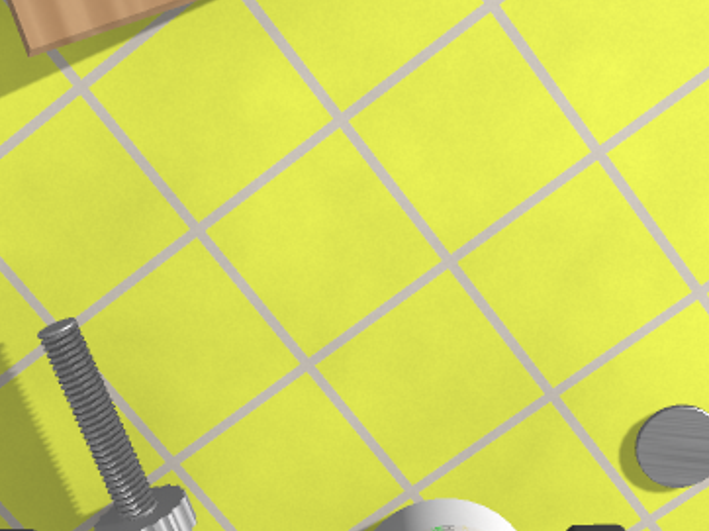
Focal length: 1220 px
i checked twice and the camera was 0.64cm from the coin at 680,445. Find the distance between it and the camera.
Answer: I think there's been a mix-up: it looks like 30.3cm, not 0.64cm.
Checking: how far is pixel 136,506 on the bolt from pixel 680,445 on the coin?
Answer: 13.3cm
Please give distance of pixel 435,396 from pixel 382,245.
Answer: 4cm
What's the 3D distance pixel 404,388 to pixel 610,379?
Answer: 5cm
